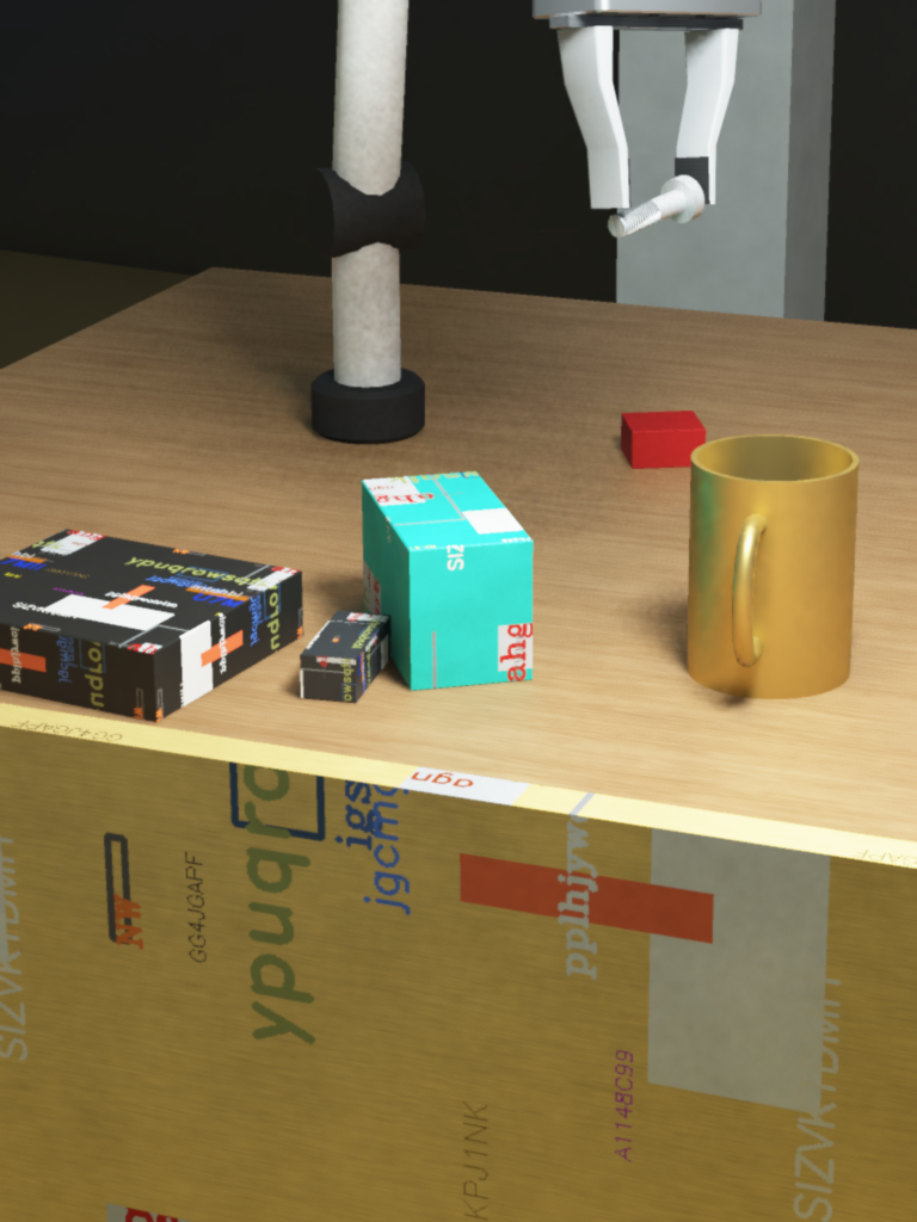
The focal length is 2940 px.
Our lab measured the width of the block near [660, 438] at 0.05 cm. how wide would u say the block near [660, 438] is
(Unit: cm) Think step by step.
0.05 cm can't be right, so I'll go by the picture.
Depth ≈ 183.0 cm
Edge pixels: (621, 441), (704, 438)
Size in pixels = √((704 − 621)² + (441 − 438)²) = 83 px
Actual size = depth × size in pixels / focal length = 183.0 × 83 / 2940 = 5.2 cm
